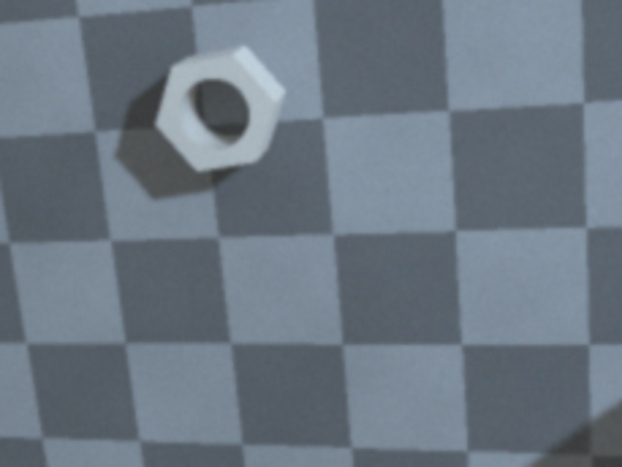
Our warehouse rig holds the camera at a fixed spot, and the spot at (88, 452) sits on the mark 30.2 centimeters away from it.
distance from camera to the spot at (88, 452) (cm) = 30.2
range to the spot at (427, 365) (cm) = 27.5
